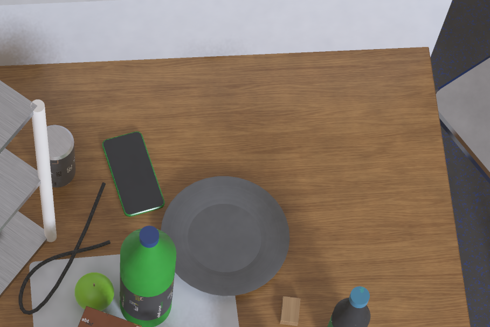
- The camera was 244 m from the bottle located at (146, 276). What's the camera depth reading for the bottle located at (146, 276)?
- About 244 cm, going by the photo. Is 244 m a typo?
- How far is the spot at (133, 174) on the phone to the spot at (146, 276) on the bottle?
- 36 cm.
